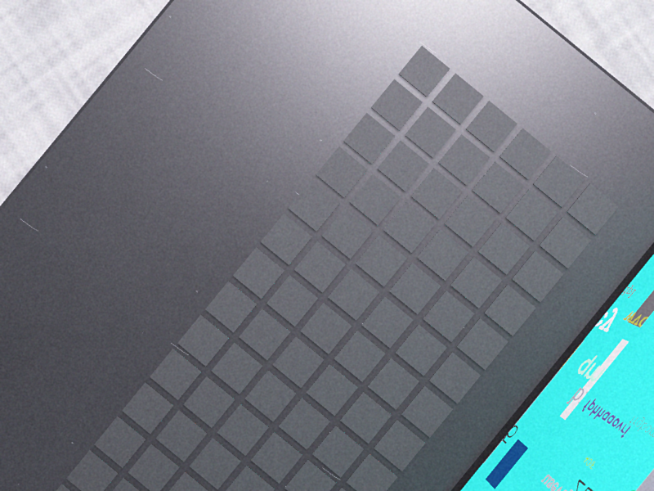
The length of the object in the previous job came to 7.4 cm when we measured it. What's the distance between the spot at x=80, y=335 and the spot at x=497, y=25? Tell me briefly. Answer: Estimated: 22.7 cm.
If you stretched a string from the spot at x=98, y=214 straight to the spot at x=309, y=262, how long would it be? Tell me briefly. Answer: approx 9.5 cm
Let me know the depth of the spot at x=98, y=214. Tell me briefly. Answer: 47.8 cm from the camera.
